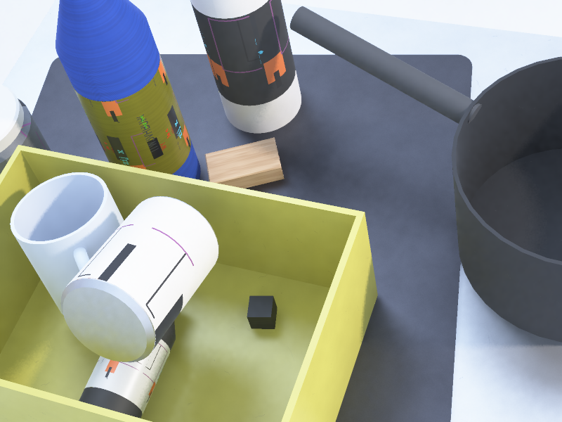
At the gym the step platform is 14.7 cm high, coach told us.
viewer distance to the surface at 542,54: 95.6 cm
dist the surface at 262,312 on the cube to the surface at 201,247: 10.8 cm
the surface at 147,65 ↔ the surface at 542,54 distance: 39.3 cm
